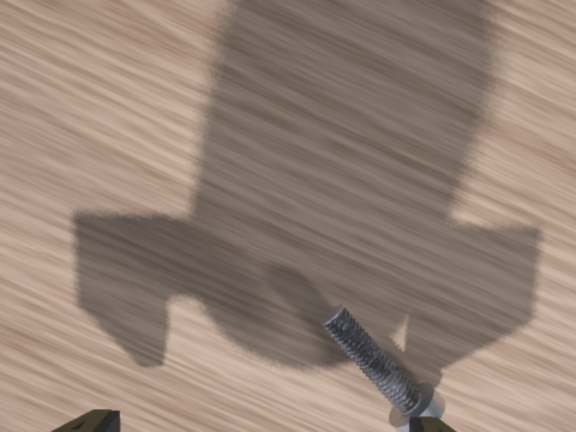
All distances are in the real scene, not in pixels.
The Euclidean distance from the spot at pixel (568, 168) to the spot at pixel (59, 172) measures 13.5 cm.
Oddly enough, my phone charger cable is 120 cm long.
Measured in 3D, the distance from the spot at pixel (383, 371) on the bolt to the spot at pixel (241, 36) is 9.3 cm.
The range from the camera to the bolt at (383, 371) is 13.5 cm.
